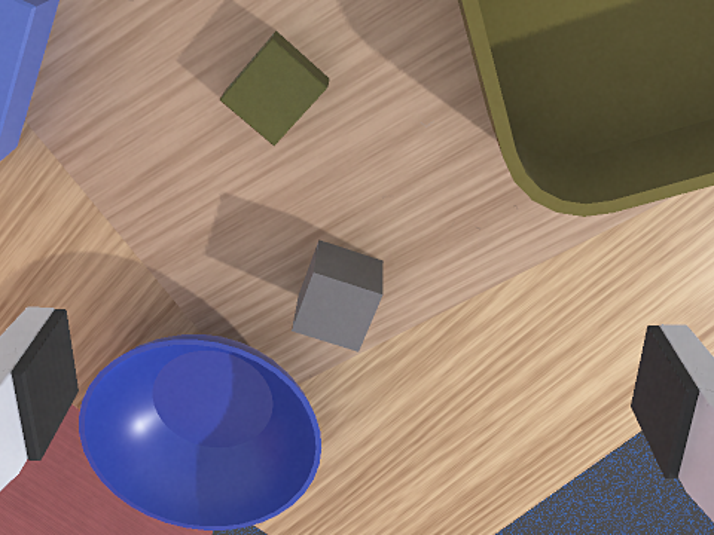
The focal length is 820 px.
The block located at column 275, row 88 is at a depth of 364 mm.
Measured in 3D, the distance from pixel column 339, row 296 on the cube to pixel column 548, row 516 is 1502 mm.
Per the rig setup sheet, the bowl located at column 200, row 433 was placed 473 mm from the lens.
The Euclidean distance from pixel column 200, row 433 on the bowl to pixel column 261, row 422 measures 37 mm.
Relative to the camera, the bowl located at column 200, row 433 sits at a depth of 473 mm.
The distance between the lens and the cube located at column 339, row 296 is 392 mm.
